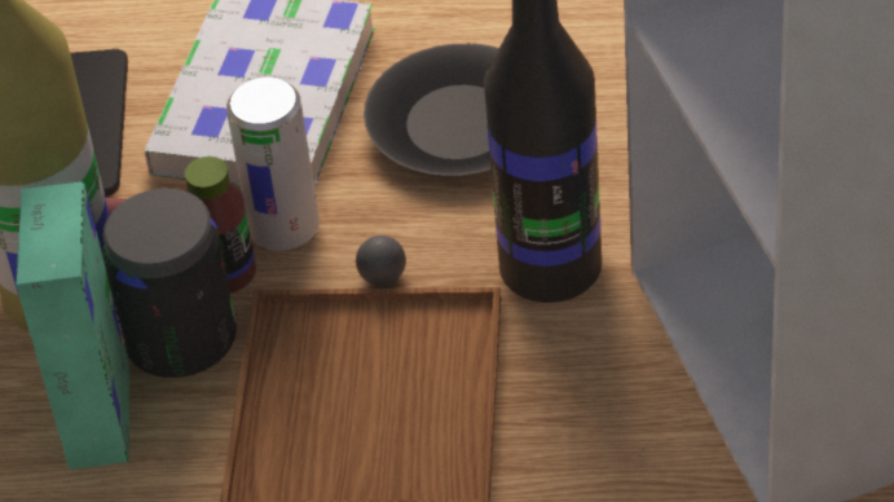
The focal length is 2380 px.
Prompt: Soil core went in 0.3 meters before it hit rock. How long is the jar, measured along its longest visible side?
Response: Around 0.13 meters.

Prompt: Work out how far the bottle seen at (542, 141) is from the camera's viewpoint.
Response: Around 1.61 meters.

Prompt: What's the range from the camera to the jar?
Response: Around 1.61 meters.

